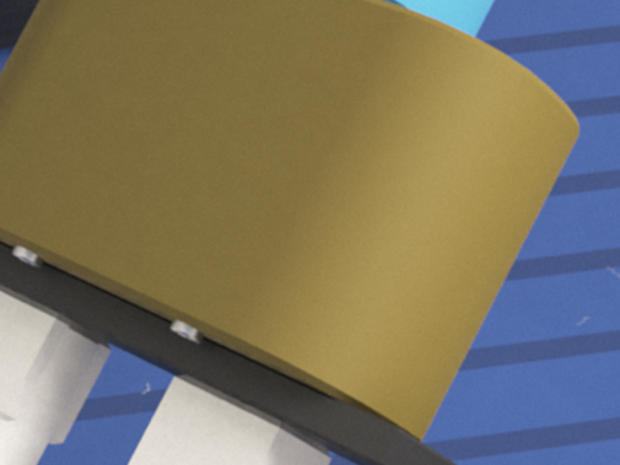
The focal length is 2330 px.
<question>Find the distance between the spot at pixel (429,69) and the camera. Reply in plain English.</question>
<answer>Measured from the camera, the spot at pixel (429,69) is 12.8 inches away.</answer>
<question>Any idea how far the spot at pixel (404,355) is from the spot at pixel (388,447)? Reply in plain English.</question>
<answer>From the spot at pixel (404,355) to the spot at pixel (388,447) it is 0.7 inches.</answer>
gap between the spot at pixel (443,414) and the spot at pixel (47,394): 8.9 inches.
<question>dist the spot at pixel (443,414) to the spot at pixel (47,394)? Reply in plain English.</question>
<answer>The 3D distance between the spot at pixel (443,414) and the spot at pixel (47,394) comes to 8.9 inches.</answer>
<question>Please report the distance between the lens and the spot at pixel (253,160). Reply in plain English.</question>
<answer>Relative to the camera, the spot at pixel (253,160) sits at a depth of 12.1 inches.</answer>
